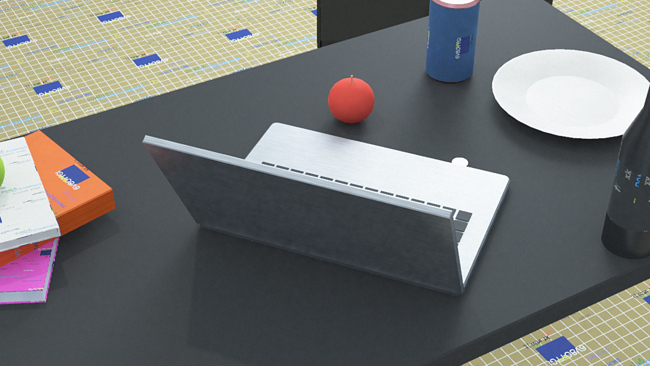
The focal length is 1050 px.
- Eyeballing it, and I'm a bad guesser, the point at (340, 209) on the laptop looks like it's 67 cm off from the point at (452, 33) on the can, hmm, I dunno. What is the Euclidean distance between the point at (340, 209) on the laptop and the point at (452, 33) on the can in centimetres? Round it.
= 47
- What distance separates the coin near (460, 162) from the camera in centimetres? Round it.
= 130
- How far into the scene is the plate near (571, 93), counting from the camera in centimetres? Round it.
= 142
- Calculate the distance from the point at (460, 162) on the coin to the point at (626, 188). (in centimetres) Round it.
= 24
